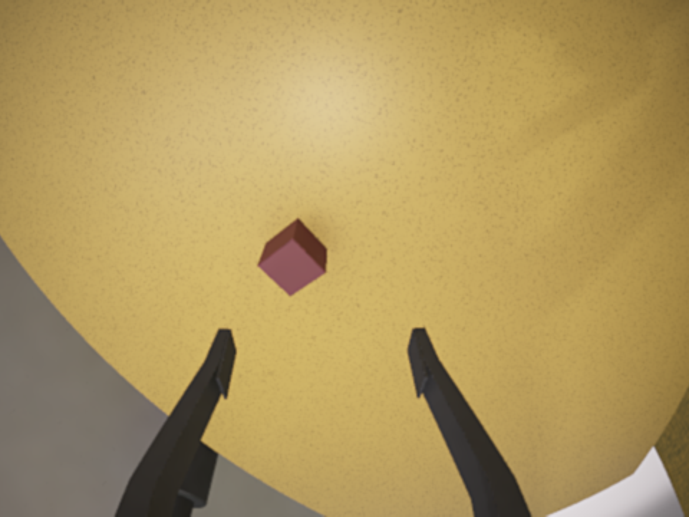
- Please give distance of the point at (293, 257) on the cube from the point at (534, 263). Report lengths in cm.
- 15.4cm
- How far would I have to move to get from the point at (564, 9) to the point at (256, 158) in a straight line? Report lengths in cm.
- 18.7cm
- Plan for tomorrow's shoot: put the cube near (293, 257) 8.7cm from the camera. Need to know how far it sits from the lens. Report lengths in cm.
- 16.9cm
